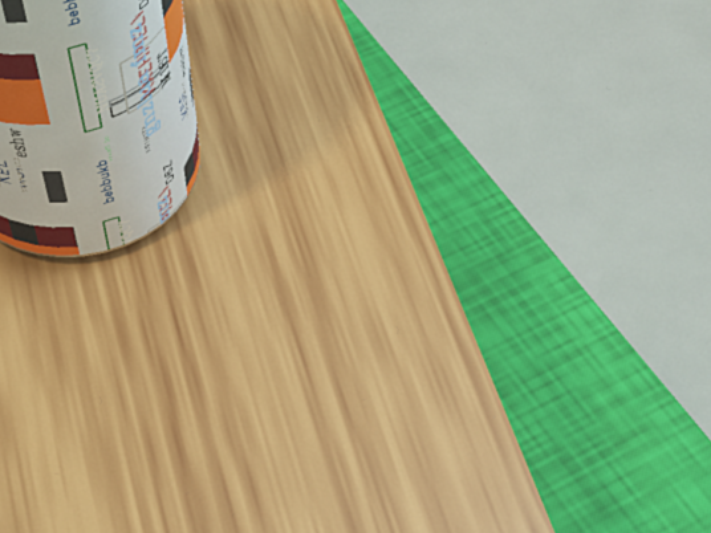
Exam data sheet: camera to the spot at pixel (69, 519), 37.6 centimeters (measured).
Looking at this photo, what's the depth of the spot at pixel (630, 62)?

177.5 centimeters

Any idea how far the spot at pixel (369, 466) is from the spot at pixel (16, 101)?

12 centimeters

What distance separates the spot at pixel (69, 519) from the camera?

37.6 centimeters

